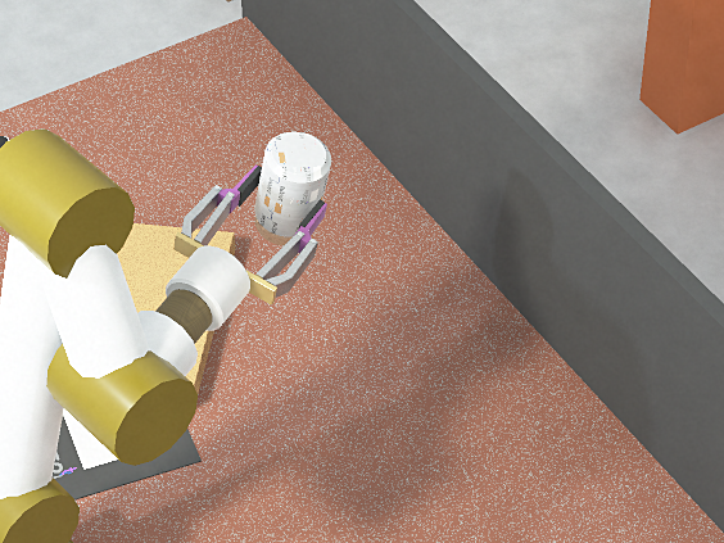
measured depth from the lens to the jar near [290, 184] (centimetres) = 201
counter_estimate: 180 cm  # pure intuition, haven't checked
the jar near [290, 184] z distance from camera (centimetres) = 201
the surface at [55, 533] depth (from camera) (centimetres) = 202
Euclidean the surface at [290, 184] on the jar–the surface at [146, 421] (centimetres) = 30
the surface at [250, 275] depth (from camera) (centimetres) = 198
